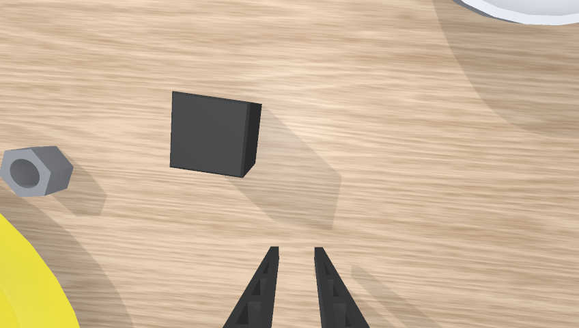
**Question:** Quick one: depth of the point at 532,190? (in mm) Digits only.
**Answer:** 134

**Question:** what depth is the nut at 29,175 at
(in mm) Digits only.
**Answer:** 139

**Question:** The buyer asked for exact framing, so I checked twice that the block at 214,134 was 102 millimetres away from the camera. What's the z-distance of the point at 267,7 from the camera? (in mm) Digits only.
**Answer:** 120

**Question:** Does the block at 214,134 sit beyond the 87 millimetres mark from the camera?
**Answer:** Yes.

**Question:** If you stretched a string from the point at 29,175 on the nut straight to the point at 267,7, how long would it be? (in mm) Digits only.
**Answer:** 161

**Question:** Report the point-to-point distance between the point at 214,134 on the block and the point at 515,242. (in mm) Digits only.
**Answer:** 175

